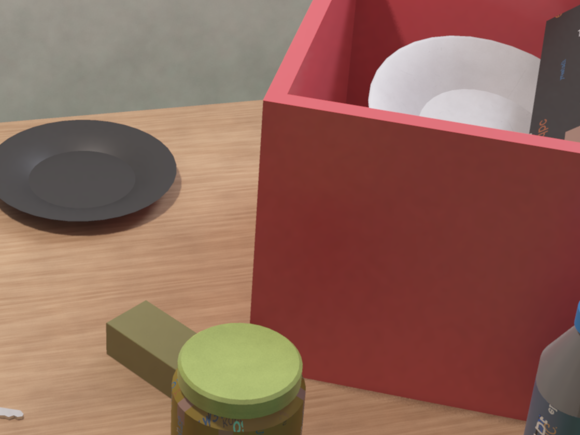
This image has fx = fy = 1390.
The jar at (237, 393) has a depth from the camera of 79.8cm.
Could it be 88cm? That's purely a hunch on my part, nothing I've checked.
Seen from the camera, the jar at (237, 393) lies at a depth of 79.8cm.
